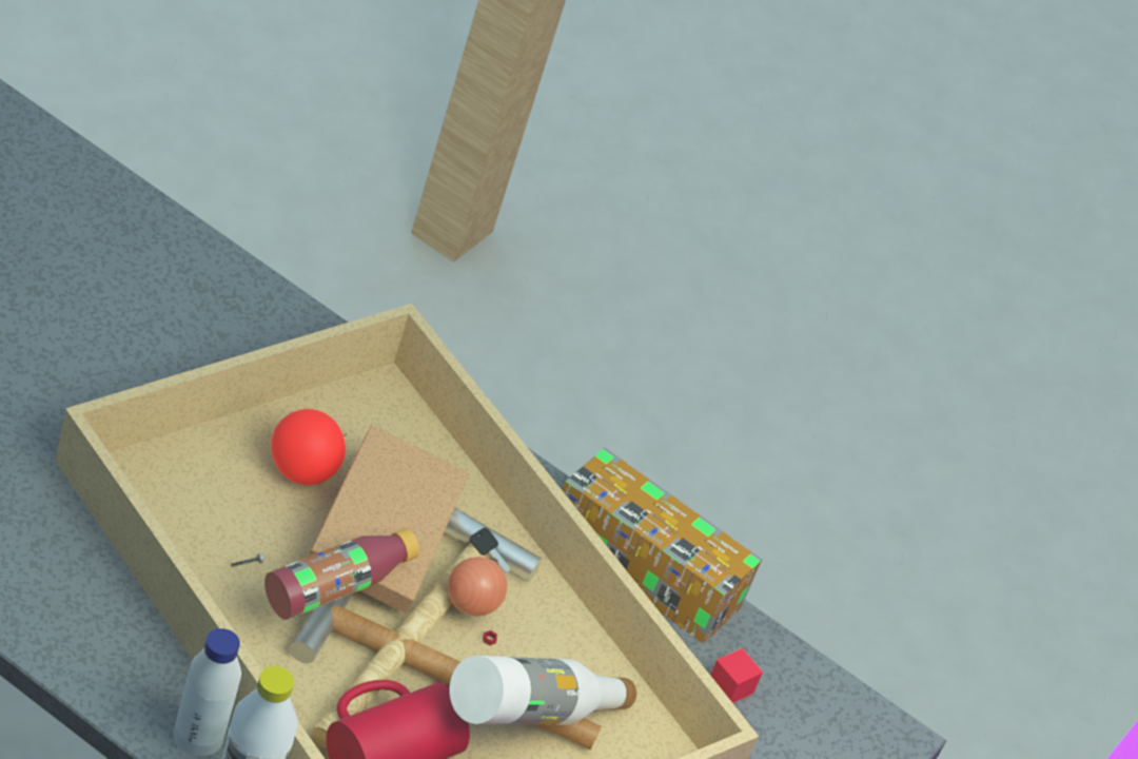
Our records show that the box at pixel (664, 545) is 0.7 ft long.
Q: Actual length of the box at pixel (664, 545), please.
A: 0.7 ft.
